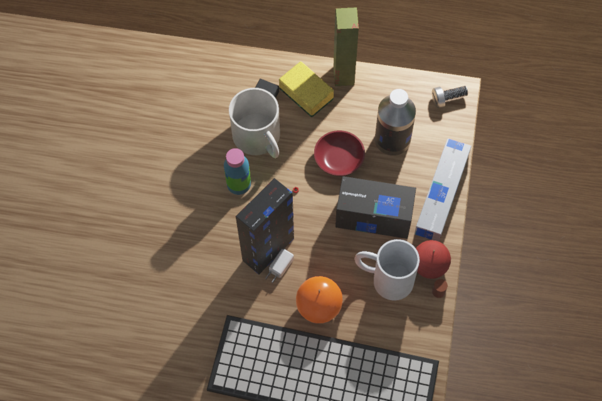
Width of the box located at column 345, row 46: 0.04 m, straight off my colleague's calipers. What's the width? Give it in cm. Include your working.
Actual size: about 4.0 cm, as given
No estimate is needed, so the answer is 4.0 cm.
